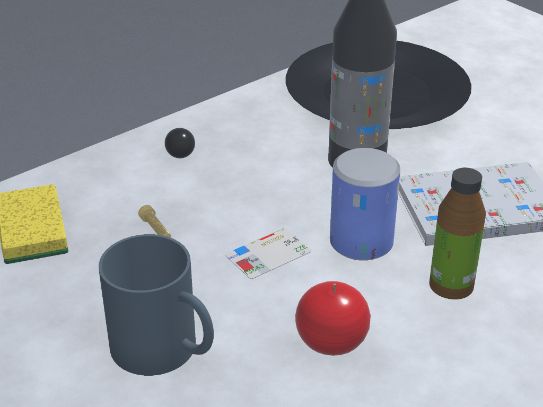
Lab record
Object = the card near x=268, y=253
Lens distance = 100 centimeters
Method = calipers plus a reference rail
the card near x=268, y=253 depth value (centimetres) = 100
